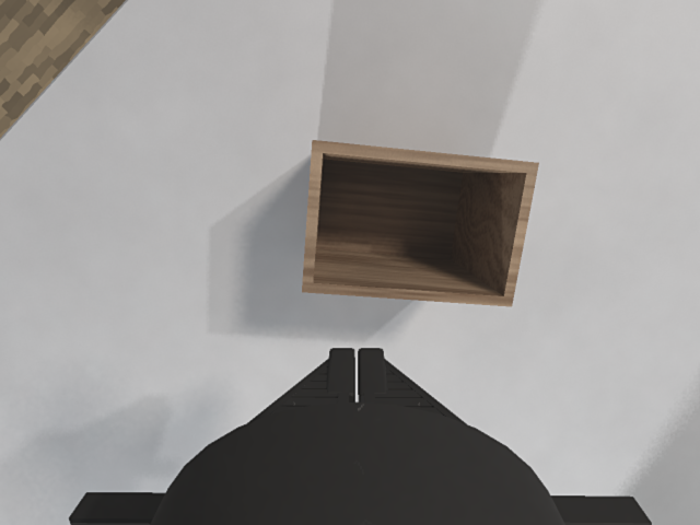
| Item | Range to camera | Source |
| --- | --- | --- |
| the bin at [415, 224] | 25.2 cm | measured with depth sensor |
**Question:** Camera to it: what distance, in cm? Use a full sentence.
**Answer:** The bin at [415, 224] sits 25.2 cm from the camera.

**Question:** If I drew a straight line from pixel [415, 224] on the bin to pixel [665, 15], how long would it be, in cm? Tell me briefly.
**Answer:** Straight-line distance, pixel [415, 224] on the bin to pixel [665, 15]: 19.2 cm.

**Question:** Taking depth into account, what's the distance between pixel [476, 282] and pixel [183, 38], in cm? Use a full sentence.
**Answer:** Pixel [476, 282] and pixel [183, 38] are 20.9 cm apart.

